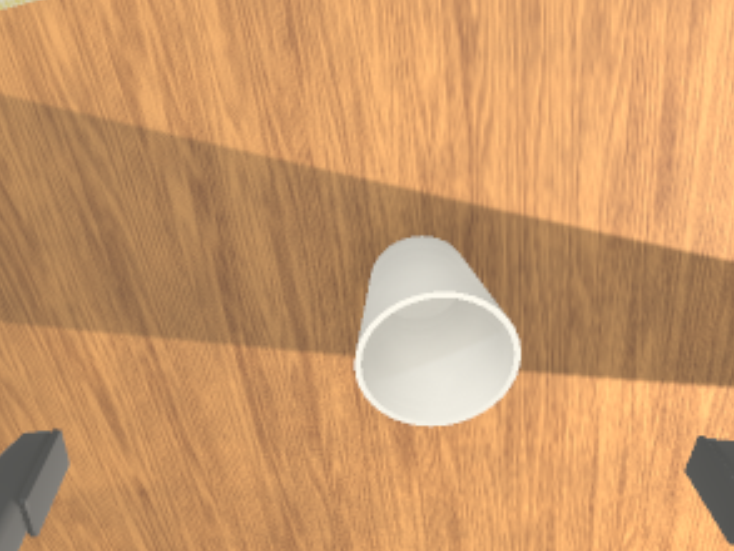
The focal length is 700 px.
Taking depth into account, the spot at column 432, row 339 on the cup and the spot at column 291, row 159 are 12.5 cm apart.
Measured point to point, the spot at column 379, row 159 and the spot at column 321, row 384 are 14.8 cm apart.
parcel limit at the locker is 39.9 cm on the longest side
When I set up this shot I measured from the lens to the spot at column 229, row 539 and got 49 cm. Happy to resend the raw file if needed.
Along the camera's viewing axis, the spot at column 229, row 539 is 49 cm out.
